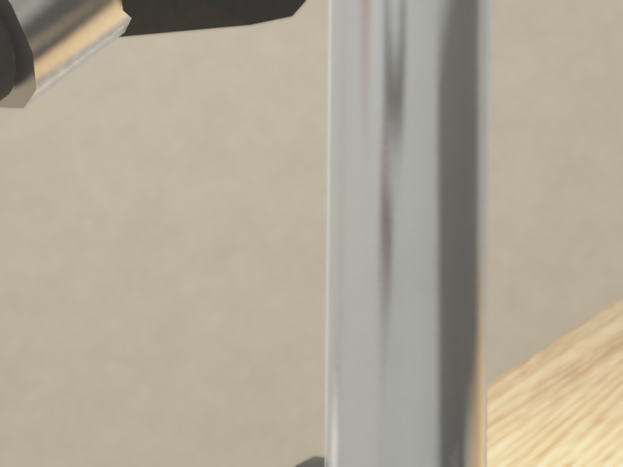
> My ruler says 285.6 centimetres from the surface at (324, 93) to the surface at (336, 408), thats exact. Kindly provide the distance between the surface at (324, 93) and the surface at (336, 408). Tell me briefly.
Straight line: 285.6 centimetres.
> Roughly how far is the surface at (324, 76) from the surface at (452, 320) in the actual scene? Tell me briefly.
It comes to 286.6 centimetres.
